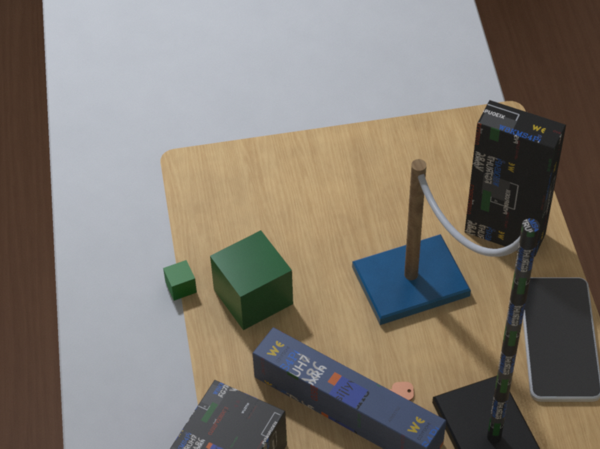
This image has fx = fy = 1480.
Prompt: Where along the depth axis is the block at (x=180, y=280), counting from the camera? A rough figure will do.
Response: I'd say 1.5 m.

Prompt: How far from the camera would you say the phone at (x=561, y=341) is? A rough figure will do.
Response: The depth is 1.5 m.

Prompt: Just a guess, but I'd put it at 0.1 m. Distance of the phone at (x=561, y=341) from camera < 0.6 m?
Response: No.

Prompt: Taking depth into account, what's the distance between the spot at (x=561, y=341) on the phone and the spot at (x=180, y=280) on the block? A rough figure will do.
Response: It comes to 0.4 m.

